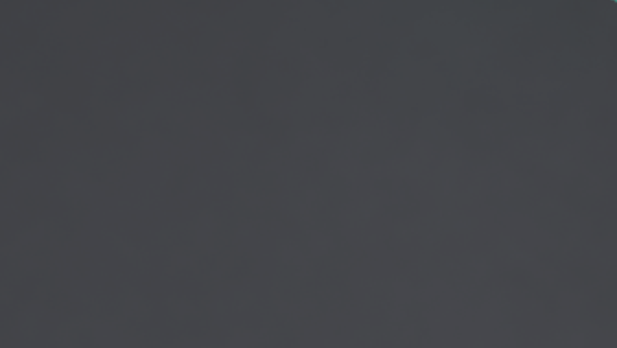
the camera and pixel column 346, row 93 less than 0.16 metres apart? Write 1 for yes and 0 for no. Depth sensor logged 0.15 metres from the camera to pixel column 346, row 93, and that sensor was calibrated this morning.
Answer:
1.
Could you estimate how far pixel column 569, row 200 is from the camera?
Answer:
0.16 metres.
